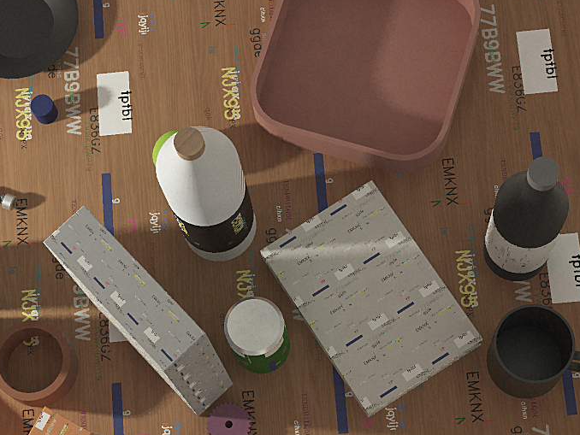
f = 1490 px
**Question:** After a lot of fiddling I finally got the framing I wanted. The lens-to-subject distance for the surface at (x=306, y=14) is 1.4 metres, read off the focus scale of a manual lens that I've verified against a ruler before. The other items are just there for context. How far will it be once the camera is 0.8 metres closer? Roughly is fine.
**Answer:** That would be 0.6 metres.

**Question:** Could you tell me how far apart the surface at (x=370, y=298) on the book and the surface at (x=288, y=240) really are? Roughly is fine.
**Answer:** Straight line: 0.1 metres.

